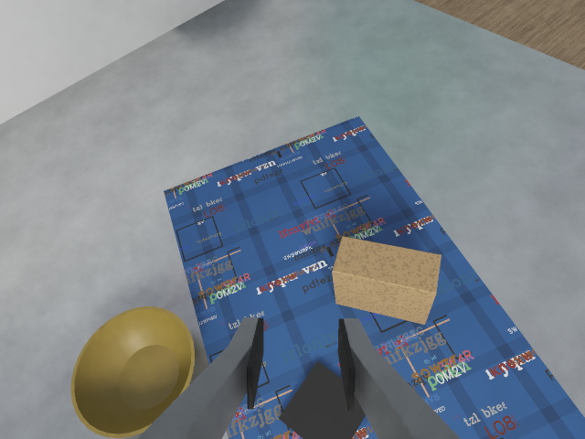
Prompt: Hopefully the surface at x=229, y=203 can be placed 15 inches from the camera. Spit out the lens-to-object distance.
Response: 19 inches

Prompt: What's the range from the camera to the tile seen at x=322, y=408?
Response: 13 inches

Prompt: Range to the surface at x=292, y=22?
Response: 26 inches

